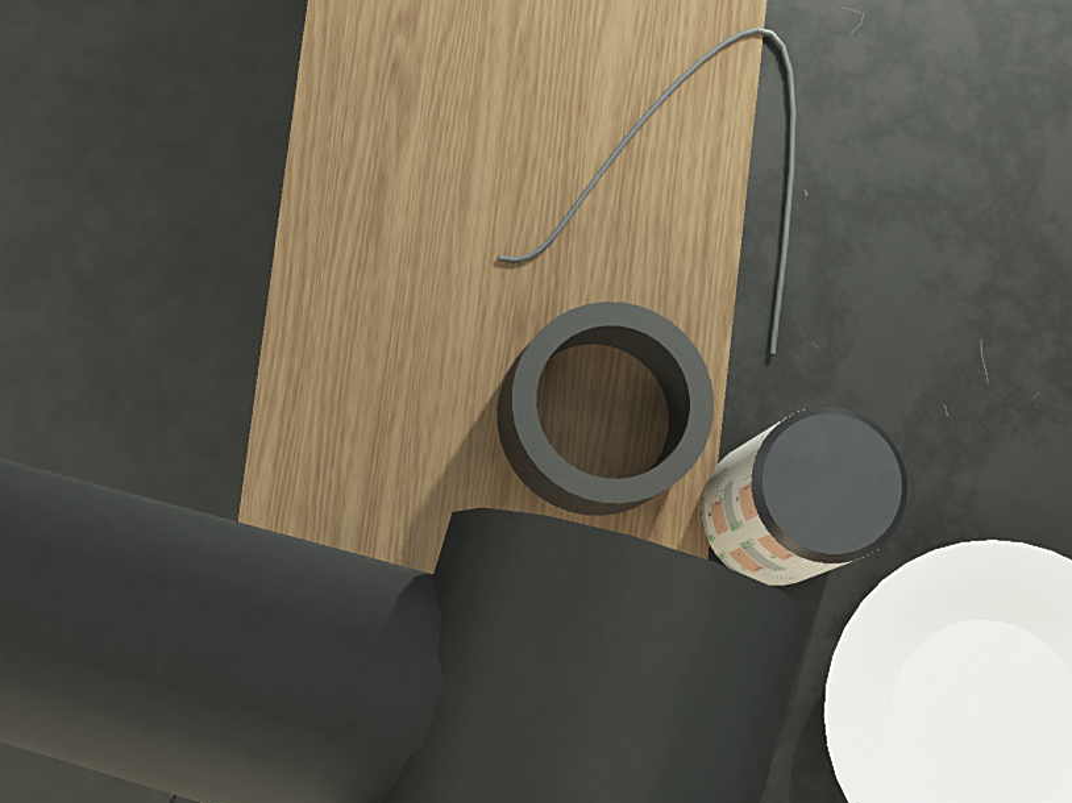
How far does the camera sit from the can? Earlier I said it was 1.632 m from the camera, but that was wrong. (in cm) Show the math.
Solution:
Actual size ~ 7.1 cm
Endpoints: (775, 425), (832, 568)
Size in pixels = sqrt((832 - 775)**2 + (568 - 425)**2) = 154 px
Focal length ~ 2580 px
Depth = focal length * actual size / size in pixels = 2580 * 7.1 / 154 = 118.9 cm
